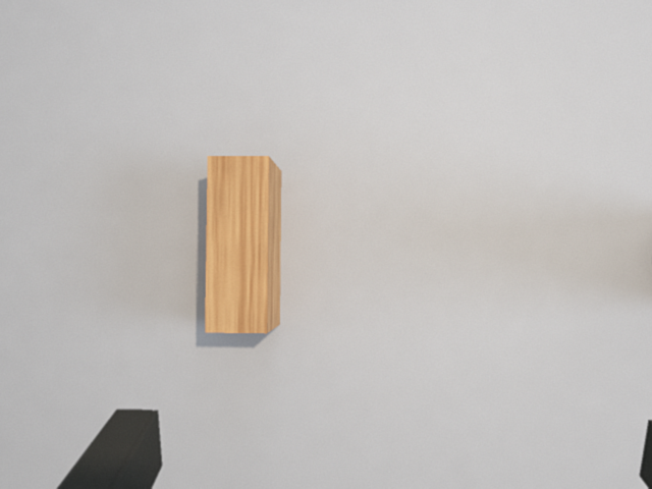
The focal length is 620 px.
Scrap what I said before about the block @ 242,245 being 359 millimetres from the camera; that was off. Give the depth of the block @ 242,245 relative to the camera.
316 millimetres
